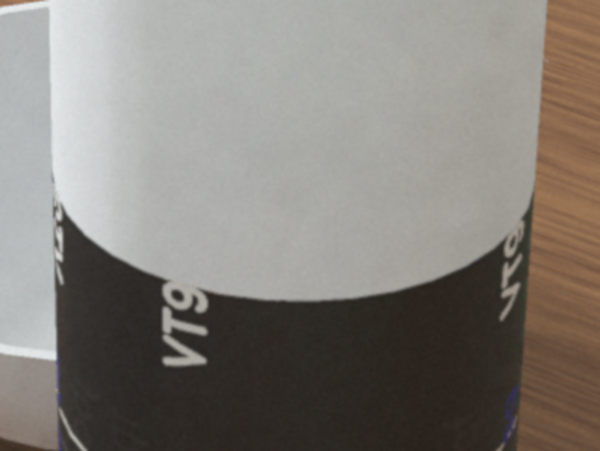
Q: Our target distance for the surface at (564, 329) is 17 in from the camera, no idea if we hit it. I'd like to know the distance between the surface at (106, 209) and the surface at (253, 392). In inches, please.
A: ~1.6 in
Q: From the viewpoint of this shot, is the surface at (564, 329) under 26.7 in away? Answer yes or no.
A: no
